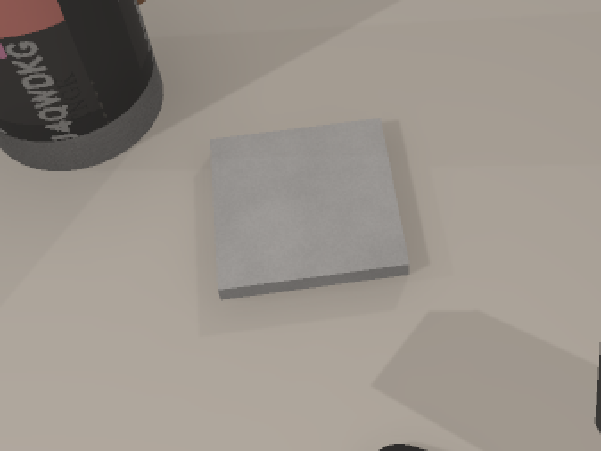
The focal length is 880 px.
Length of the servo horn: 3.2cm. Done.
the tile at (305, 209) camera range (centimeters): 25.4
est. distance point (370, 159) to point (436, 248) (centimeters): 3.4
